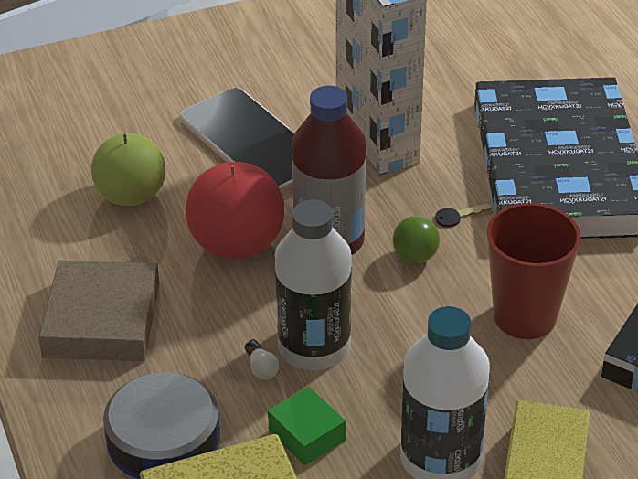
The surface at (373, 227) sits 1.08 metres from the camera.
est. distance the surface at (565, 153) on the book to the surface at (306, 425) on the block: 0.29 metres
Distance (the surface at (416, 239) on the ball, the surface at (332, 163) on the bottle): 0.08 metres
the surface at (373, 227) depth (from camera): 1.08 metres
